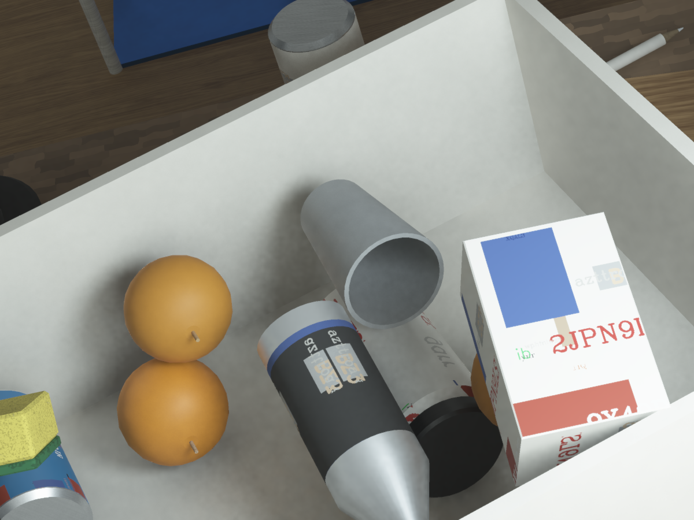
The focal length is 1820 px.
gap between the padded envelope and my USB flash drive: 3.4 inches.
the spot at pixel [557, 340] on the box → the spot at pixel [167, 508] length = 13.9 inches
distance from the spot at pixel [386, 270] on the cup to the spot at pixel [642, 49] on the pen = 13.3 inches
